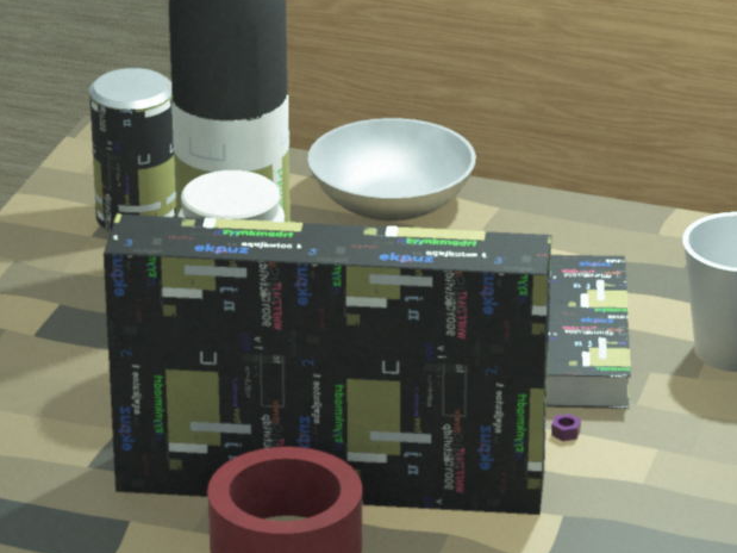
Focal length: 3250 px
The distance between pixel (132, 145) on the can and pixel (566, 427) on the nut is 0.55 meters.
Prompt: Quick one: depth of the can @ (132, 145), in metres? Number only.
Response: 3.16

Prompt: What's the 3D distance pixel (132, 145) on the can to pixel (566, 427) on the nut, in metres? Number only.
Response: 0.55

